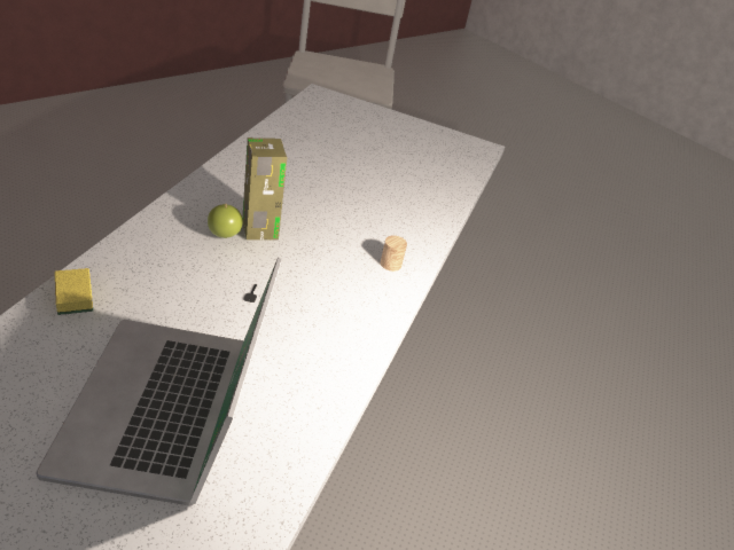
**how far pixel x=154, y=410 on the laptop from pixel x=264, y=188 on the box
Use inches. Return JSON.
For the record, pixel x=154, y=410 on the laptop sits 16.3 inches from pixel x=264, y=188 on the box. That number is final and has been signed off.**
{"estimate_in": 16.3}

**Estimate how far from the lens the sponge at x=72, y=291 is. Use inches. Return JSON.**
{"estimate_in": 38}

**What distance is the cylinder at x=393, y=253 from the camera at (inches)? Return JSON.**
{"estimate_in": 44.9}

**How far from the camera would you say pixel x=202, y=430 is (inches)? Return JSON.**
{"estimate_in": 32.9}

